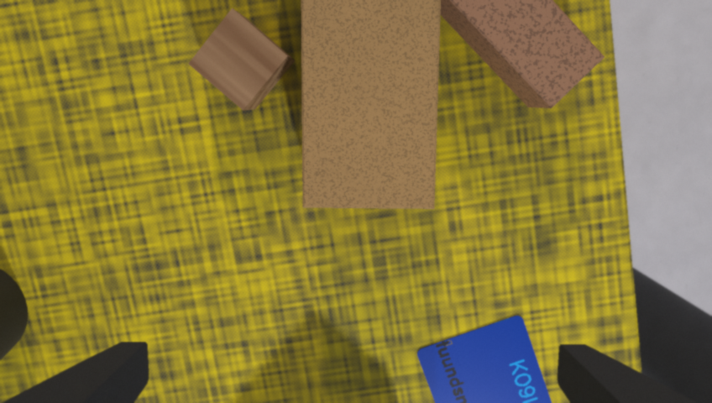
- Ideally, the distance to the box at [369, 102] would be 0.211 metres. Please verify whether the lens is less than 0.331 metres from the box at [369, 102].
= Yes.
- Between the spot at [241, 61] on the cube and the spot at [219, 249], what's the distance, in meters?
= 0.092
